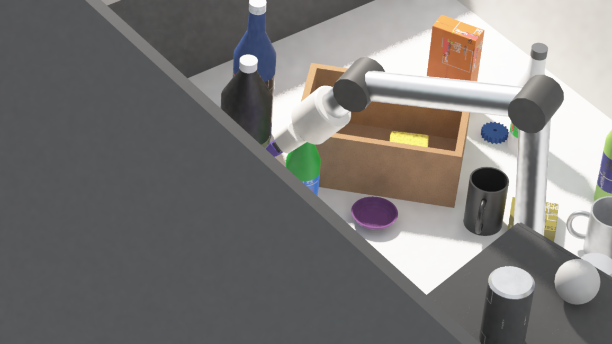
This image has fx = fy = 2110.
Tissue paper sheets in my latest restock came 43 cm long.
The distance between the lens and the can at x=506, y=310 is 295 cm.
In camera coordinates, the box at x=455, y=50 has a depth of 387 cm.
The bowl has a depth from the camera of 373 cm.
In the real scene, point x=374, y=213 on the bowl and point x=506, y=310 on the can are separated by 81 cm, point to point.
